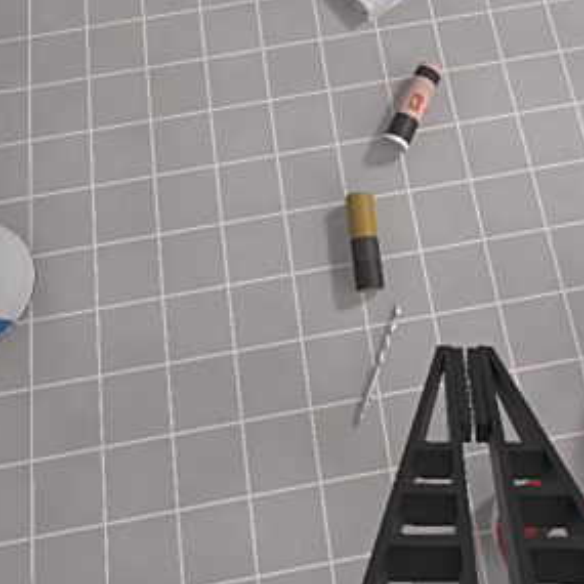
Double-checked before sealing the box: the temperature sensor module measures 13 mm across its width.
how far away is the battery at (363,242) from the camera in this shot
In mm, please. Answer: About 270 mm
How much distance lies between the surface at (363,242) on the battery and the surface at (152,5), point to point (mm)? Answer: About 197 mm
